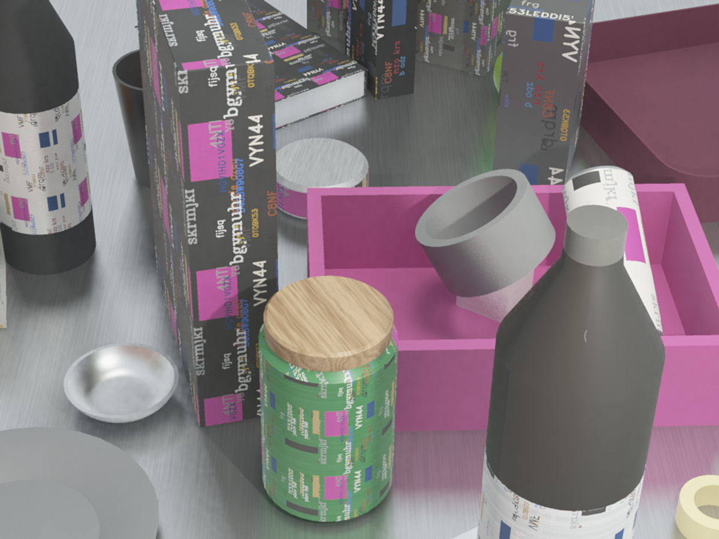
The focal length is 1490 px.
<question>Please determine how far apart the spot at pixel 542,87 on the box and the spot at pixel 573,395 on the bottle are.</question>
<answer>Around 0.559 m.</answer>
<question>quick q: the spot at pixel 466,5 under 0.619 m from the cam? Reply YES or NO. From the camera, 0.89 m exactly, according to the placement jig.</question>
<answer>NO</answer>
